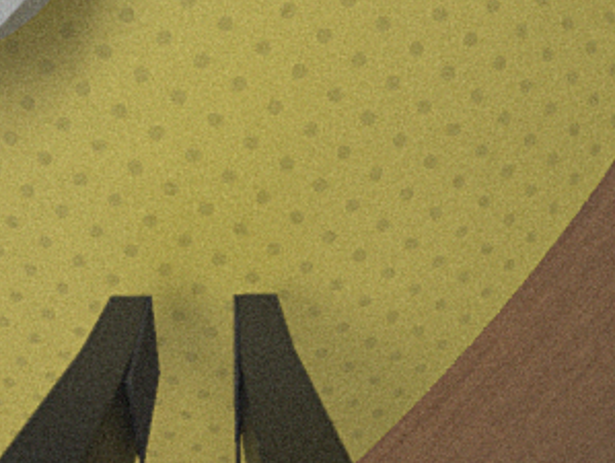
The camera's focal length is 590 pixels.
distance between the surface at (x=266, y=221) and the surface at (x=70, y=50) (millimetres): 55
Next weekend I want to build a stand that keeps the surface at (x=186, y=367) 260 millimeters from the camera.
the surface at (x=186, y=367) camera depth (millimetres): 144
